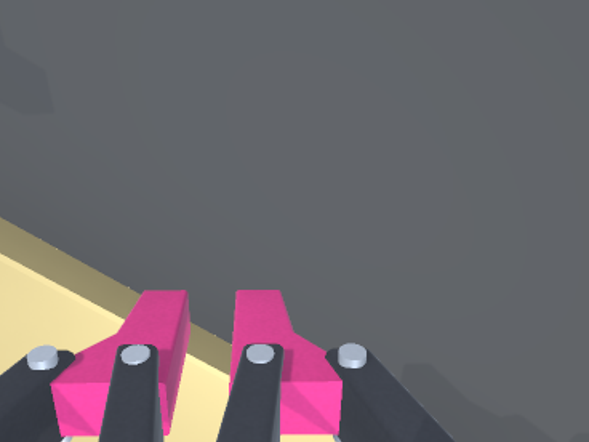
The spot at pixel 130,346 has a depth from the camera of 85 mm.
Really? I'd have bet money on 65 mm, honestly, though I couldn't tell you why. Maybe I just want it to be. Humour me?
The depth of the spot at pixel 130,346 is 85 mm.
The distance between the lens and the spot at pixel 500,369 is 199 mm.
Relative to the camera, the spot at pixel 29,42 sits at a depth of 149 mm.
